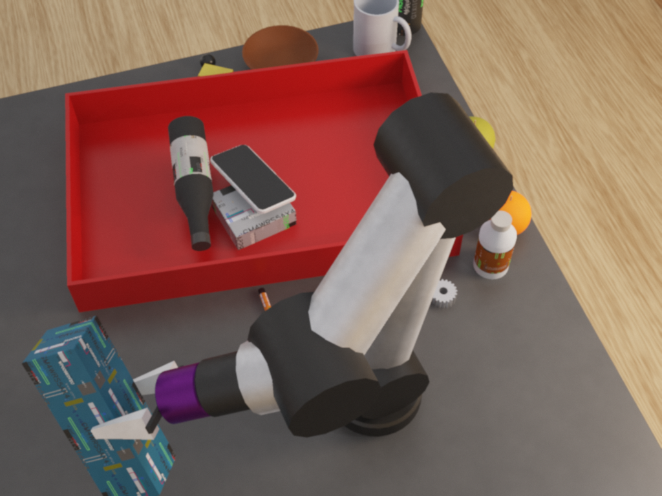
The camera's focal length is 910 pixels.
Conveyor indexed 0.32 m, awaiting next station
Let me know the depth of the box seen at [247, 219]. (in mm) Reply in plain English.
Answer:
In camera coordinates, the box seen at [247, 219] has a depth of 1453mm.
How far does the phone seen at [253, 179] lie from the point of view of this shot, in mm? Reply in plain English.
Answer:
The phone seen at [253, 179] is at a depth of 1480mm.
